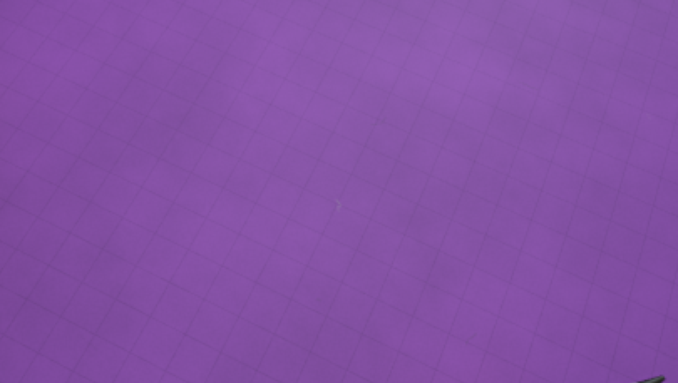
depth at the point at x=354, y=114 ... 280 mm
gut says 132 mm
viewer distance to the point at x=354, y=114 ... 280 mm
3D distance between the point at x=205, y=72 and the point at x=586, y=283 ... 163 mm
